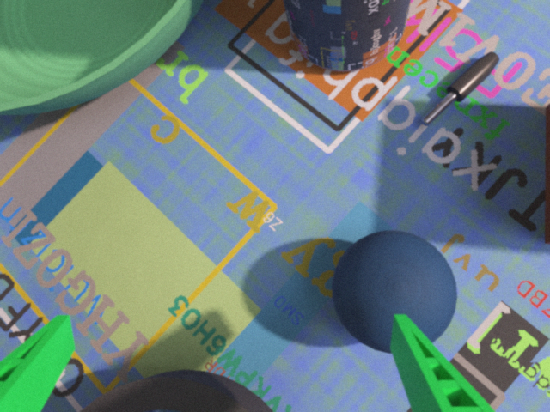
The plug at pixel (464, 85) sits 19 centimeters from the camera.
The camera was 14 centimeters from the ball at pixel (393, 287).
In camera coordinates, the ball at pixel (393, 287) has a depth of 14 centimeters.
